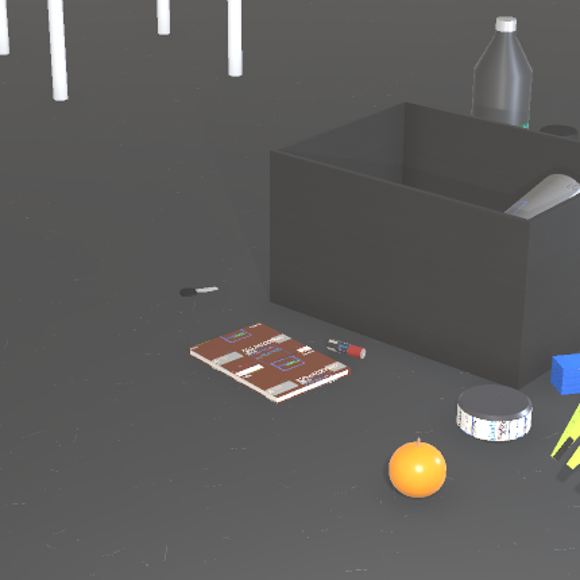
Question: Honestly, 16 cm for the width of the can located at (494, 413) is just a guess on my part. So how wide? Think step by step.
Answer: Depth: about 172.7 cm
Endpoints: (457, 413), (530, 413)
Span in the image = 530 - 457 = 73 px
Focal length: about 1510 px
Actual span = depth * span in the image / focal length = 172.7 * 73 / 1510 = 8.3 cm
